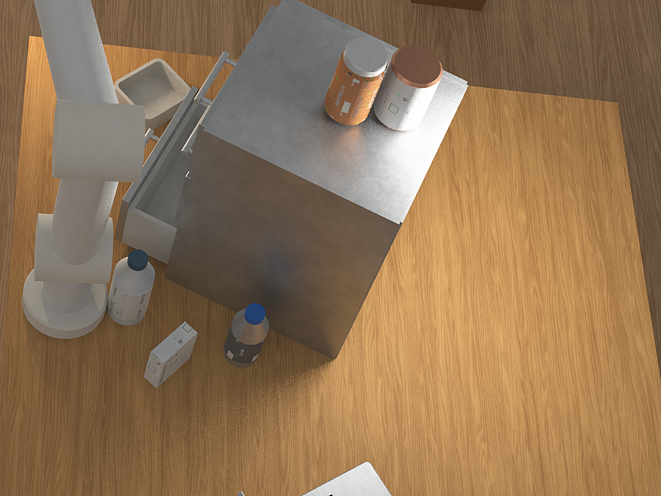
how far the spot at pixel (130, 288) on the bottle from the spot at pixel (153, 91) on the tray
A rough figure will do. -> Around 47 centimetres, point to point.
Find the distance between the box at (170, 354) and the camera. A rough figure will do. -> The box at (170, 354) sits about 237 centimetres away.
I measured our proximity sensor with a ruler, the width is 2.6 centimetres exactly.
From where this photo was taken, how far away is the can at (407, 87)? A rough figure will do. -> 218 centimetres or so.
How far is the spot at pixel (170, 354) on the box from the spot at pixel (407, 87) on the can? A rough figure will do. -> roughly 54 centimetres
